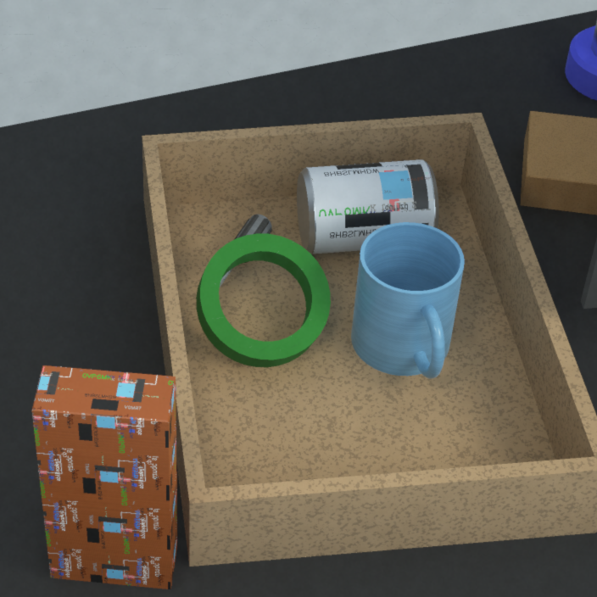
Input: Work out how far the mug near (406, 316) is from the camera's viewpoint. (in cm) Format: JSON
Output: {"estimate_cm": 118.2}
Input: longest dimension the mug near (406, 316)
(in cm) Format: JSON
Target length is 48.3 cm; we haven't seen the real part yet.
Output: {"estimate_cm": 12.2}
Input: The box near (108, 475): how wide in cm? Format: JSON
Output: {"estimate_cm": 9.2}
